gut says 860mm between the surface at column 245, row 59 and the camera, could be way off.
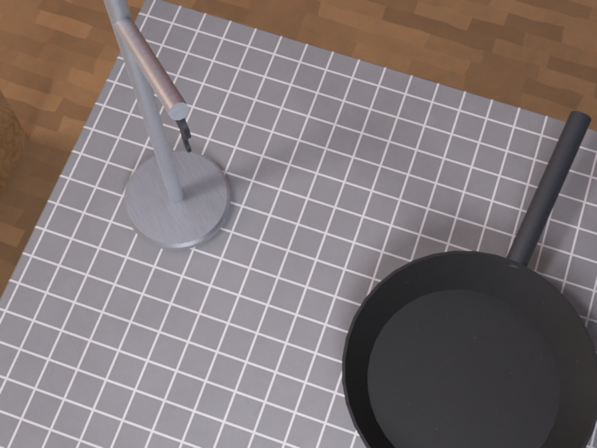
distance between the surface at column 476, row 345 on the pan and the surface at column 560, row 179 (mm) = 183
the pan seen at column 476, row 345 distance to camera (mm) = 893
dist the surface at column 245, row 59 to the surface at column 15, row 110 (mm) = 804
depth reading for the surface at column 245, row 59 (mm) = 1014
